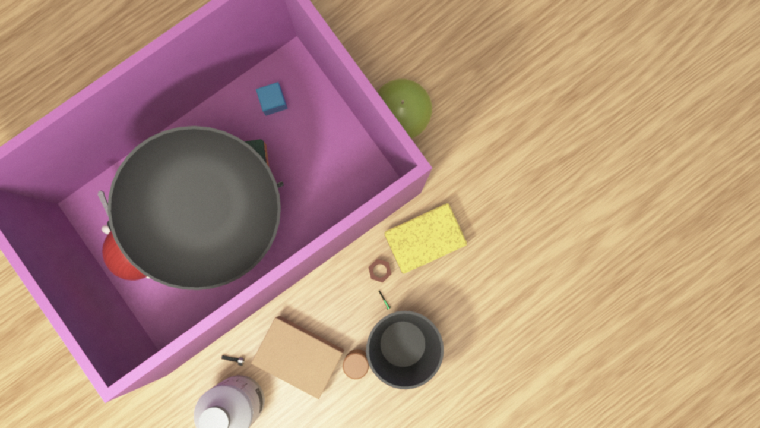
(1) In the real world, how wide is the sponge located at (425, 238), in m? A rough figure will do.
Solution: 0.05m.
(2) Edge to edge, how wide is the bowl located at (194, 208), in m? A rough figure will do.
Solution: 0.17m.
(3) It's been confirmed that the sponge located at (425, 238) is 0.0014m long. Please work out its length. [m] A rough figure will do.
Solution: It looks closer to 0.09m, so I'd double-check that 0.0014m.
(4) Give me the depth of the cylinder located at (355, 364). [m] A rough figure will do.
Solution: 0.92m.
